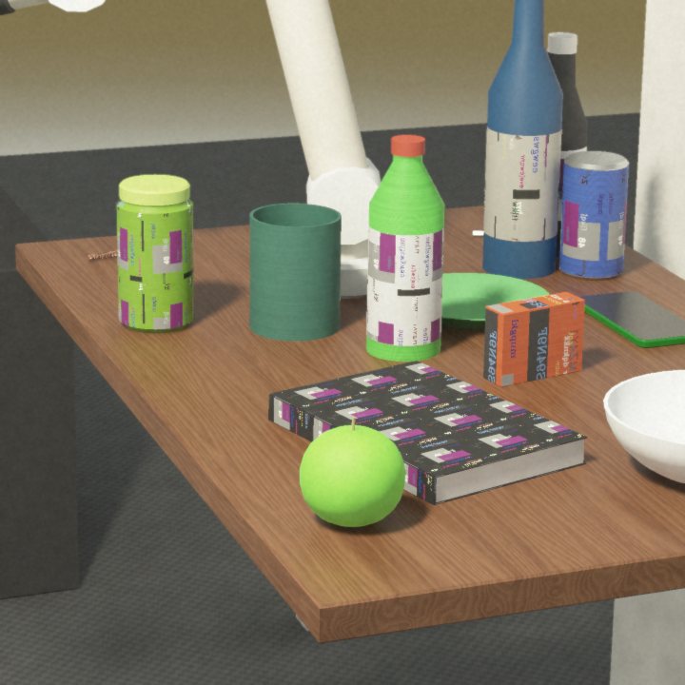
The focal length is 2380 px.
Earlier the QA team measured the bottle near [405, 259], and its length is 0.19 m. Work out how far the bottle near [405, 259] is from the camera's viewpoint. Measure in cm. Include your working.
Real span ≈ 19.0 cm (given)
Opposite edges: (403, 361), (408, 135)
Apparent span = √((408 - 403)² + (361 - 135)²) = 226 px
Depth = focal length × real span / apparent span = 2380 × 19.0 / 226 = 200.1 cm
